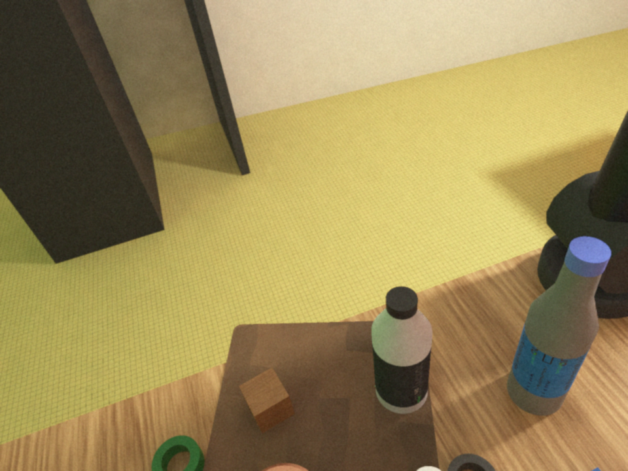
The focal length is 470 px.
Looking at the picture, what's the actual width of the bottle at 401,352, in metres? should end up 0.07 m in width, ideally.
Maybe 0.057 meters.

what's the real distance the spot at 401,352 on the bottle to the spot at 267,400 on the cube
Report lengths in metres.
Roughly 0.169 meters in a straight line.

